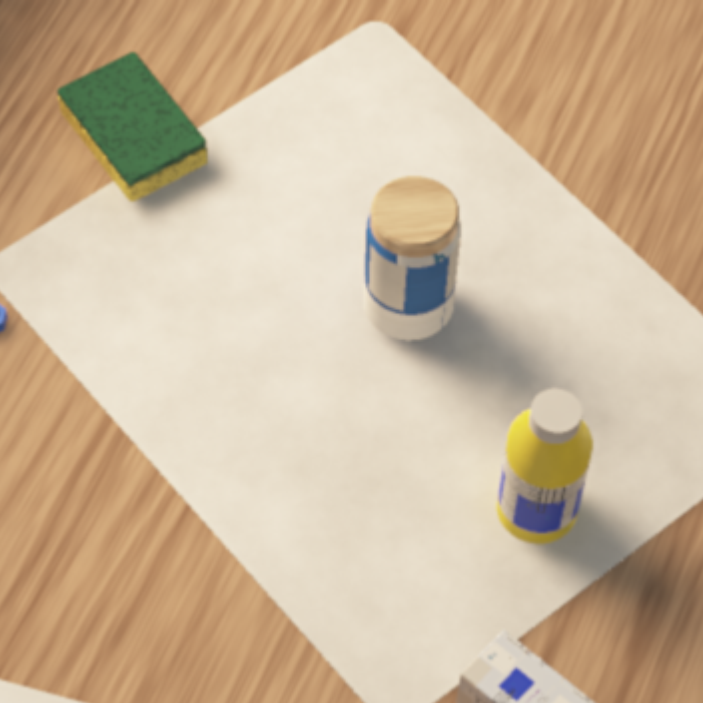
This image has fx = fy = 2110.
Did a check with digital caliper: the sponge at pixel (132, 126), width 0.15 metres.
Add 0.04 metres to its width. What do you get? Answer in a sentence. That comes to 0.19 metres.
